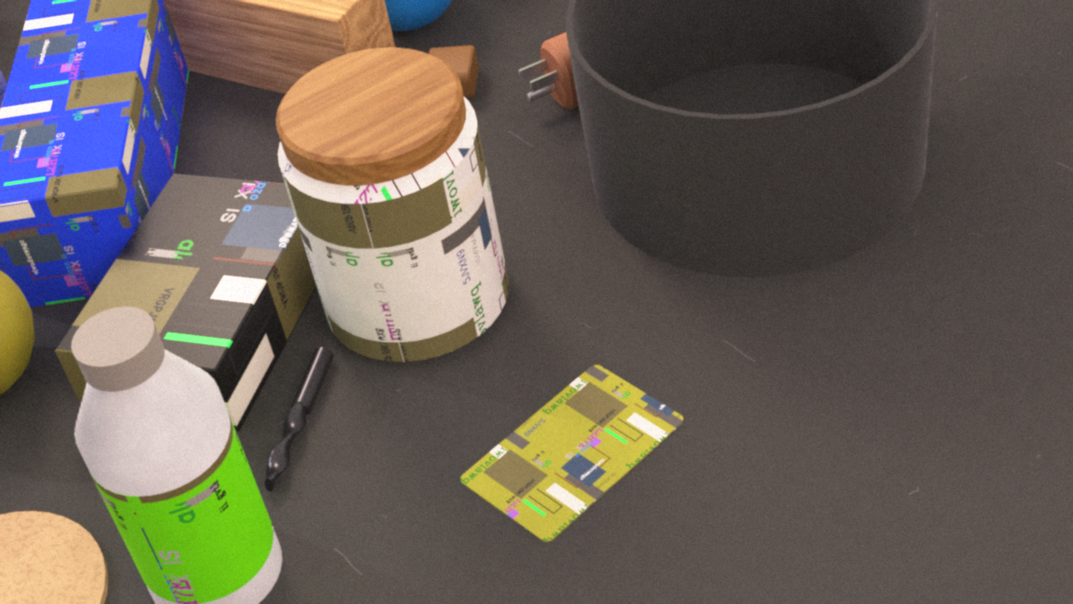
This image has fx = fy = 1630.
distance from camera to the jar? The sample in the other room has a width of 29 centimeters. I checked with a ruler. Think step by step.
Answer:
Actual span ≈ 8.5 cm
Endpoints: (300, 233), (487, 175)
Span in pixels = √((487 - 300)² + (233 - 175)²) = 196 px
Depth = focal length × actual span / span in pixels = 1630 × 8.5 / 196 = 70.7 cm
